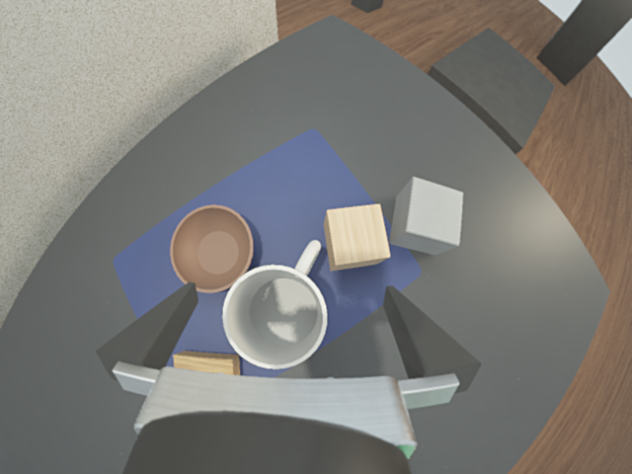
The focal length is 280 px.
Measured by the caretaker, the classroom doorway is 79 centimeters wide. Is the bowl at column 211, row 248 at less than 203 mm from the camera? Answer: no
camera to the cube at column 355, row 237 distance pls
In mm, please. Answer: 270 mm
